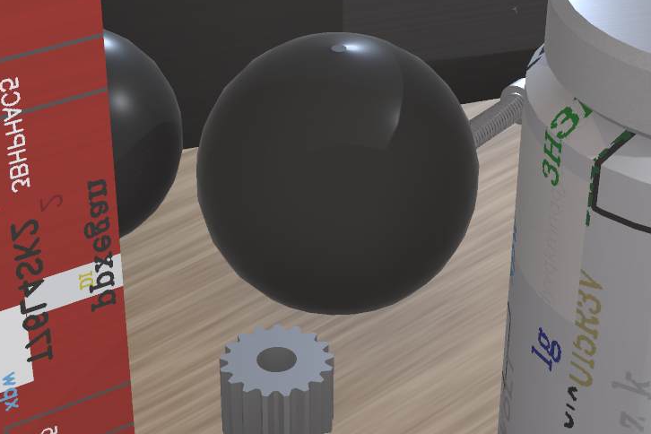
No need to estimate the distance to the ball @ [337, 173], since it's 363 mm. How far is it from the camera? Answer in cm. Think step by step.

Distance = 36.3 cm (from the question)
No estimate is needed, so the answer is 36.3 cm.
